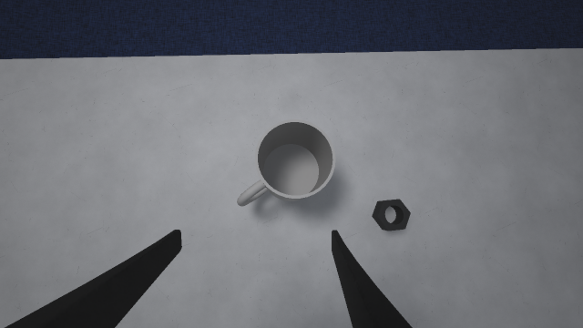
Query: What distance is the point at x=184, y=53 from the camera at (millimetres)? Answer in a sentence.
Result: The depth is 1361 millimeters.
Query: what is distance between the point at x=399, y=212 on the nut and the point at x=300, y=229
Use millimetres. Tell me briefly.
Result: About 135 millimeters, straight-line.
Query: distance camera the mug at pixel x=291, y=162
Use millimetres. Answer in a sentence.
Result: It's roughly 332 millimeters from the lens.
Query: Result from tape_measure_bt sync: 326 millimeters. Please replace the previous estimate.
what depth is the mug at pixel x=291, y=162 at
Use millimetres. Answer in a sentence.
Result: The camera is 326 millimeters from the mug at pixel x=291, y=162.
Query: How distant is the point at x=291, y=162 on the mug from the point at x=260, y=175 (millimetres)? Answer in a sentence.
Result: I get 98 millimeters.
